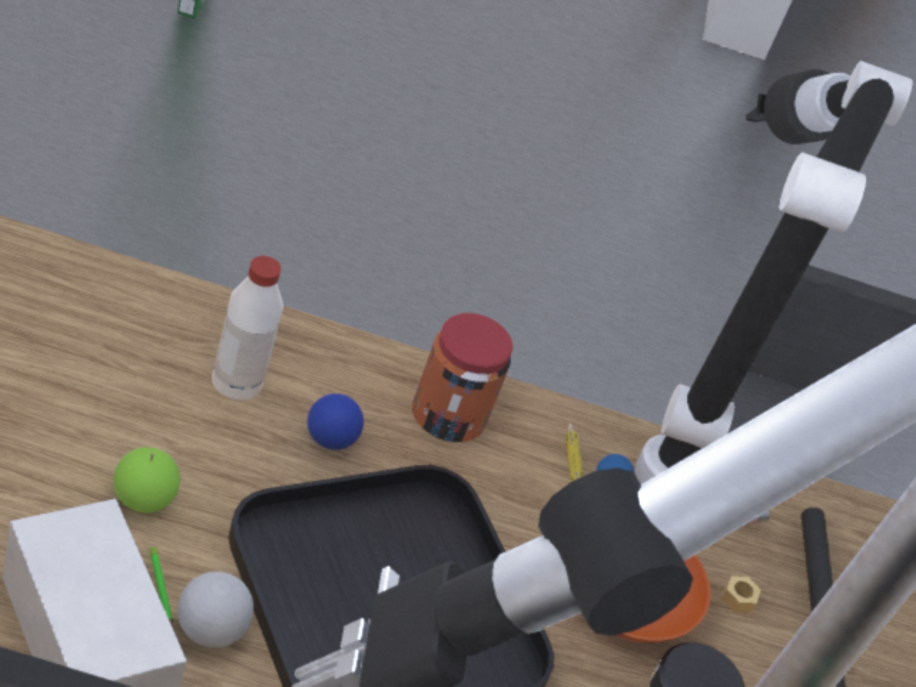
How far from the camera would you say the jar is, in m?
It's about 1.77 metres away.

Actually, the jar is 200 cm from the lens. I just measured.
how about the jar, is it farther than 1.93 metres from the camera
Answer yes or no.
yes

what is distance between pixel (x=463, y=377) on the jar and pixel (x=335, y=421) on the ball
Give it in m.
It comes to 0.15 metres.

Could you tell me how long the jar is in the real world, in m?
0.15 metres.

